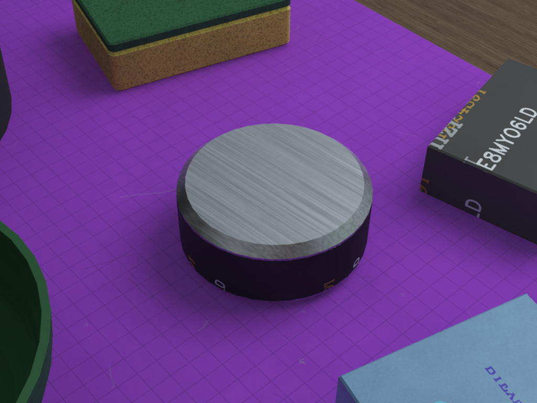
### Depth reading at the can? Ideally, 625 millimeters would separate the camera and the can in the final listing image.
about 342 millimeters

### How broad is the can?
about 81 millimeters

